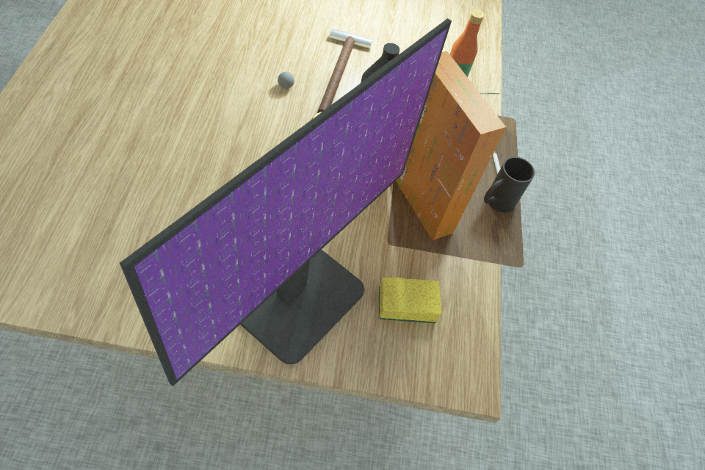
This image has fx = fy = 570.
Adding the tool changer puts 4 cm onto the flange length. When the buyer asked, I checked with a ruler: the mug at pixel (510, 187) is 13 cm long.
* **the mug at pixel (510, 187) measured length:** 13 cm
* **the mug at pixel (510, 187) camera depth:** 127 cm
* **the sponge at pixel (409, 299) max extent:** 12 cm
